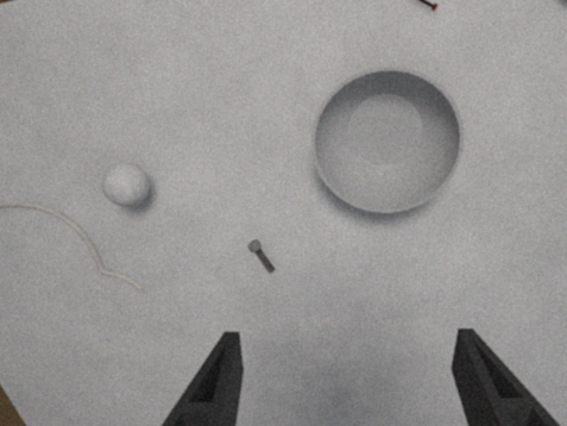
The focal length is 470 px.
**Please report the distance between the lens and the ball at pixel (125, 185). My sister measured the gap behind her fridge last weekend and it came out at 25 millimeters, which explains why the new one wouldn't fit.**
414 millimeters

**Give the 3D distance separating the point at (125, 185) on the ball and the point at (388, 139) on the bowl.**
228 millimeters

